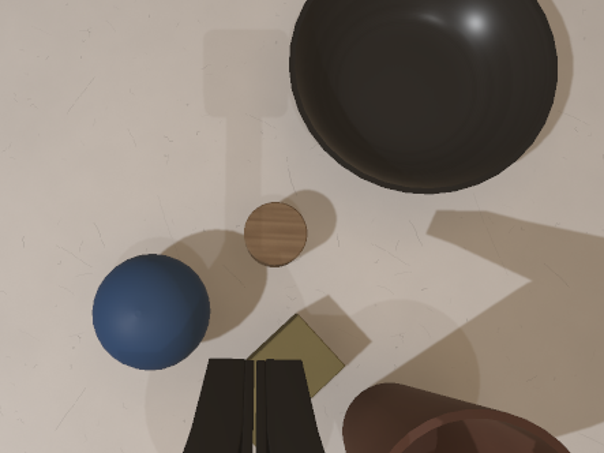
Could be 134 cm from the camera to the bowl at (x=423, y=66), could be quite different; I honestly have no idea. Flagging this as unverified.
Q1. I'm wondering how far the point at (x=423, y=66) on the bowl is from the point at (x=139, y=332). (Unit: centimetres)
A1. 21.2 cm.

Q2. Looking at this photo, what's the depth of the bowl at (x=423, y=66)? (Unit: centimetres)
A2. 28.2 cm.

